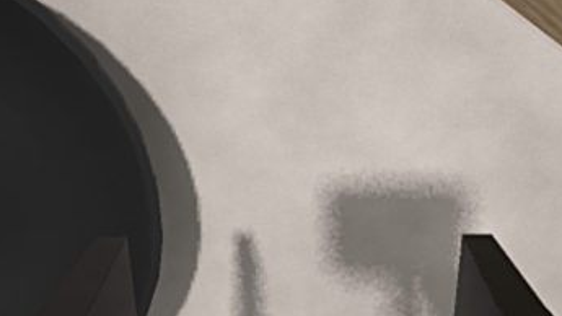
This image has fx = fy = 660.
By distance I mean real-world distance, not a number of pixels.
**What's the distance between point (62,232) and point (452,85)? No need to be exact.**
Around 7in.

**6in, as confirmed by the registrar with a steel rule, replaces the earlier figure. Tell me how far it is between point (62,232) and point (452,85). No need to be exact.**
The answer is 6in.

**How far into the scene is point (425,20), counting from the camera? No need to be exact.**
It's 9in away.

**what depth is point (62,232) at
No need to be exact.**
The depth is 10in.

